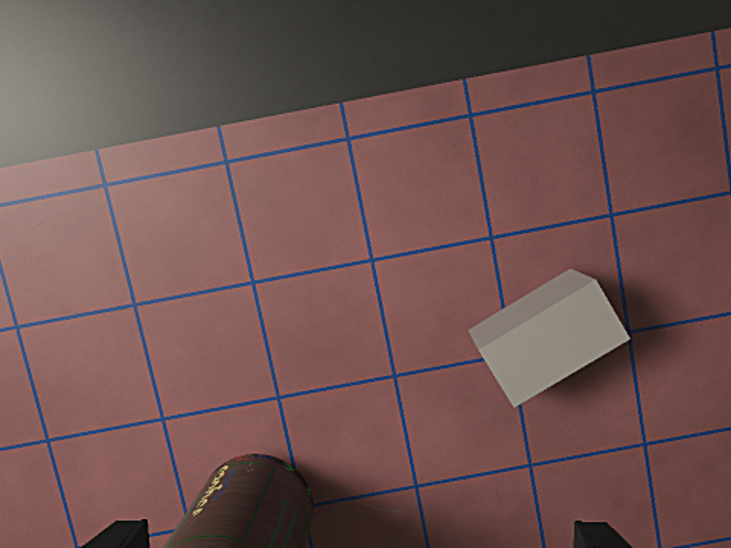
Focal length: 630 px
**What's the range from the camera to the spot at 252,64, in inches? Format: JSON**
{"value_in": 11}

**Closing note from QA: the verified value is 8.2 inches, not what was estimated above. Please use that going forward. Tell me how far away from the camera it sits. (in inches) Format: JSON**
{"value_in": 8.2}

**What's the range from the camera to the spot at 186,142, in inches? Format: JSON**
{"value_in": 8.3}

